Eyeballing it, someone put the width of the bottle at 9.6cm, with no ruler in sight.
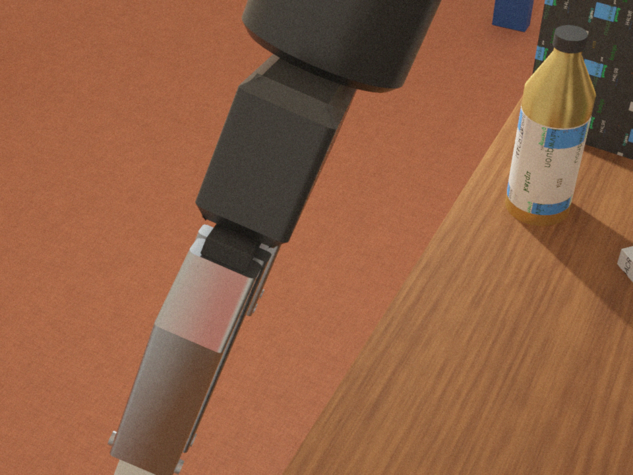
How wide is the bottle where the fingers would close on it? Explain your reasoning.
Depth ≈ 89.3 cm
Edges: (518, 117), (587, 132)
Apparent size = √((587 - 518)² + (132 - 117)²) = 71 px
Focal length ≈ 910 px
Actual size = depth × apparent size / focal length = 89.3 × 71 / 910 = 7.0 cm
